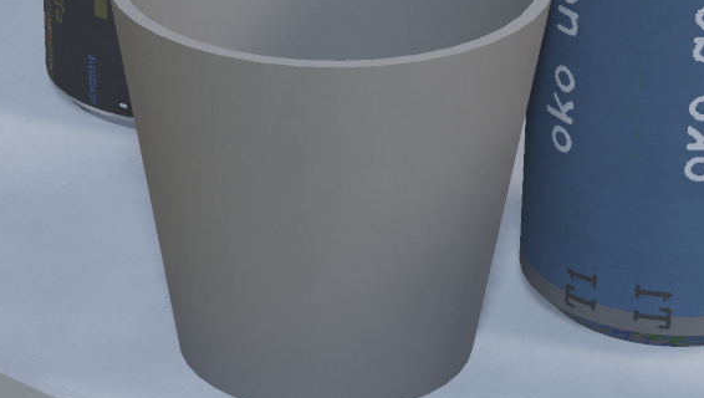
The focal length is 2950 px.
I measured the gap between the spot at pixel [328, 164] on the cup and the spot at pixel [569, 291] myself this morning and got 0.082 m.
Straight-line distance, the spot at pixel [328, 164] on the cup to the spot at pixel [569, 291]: 0.082 m.
